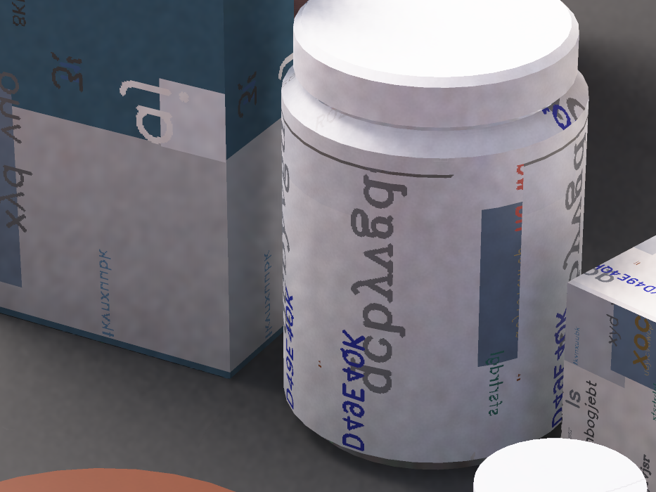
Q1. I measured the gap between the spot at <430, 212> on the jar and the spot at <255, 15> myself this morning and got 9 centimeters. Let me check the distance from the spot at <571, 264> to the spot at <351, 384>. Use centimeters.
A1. 7.1 centimeters.

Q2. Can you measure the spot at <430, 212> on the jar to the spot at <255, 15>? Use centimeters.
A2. 9 centimeters.

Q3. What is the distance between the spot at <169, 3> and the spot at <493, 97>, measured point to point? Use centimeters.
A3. 10.6 centimeters.

